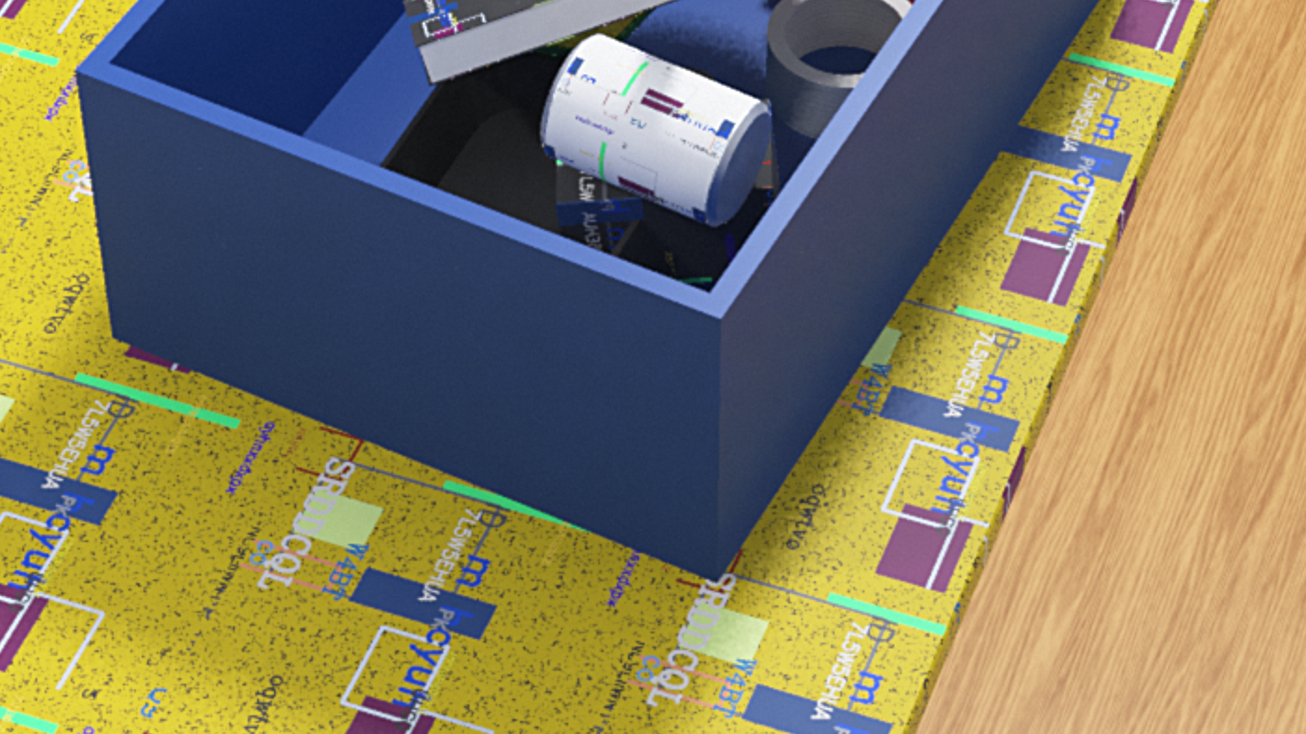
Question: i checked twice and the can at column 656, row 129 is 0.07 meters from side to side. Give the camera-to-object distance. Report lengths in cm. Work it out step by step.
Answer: True size ≈ 7.0 cm (as stated)
Edge pixels: (630, 189), (681, 69)
Size in pixels = √((681 - 630)² + (189 - 69)²) = 130 px
Focal length ≈ 4170 px
Depth = focal length × true size / size in pixels = 4170 × 7.0 / 130 = 224.5 cm
